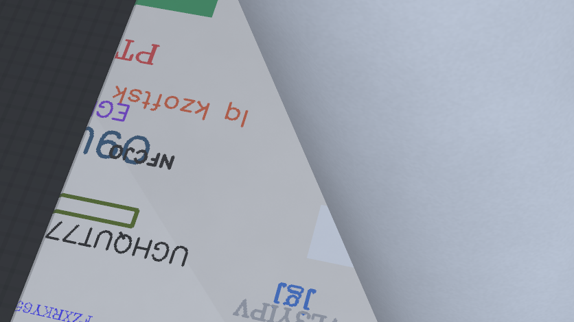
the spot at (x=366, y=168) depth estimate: 21.4 centimetres
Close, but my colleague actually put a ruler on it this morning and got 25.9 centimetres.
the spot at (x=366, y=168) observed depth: 25.9 centimetres
